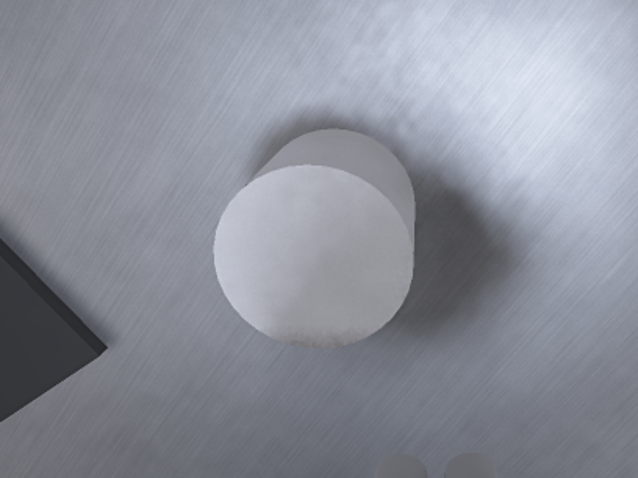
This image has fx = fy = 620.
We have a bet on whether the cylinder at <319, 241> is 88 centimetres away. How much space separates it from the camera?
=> Roughly 19.1 centimetres from the viewpoint.
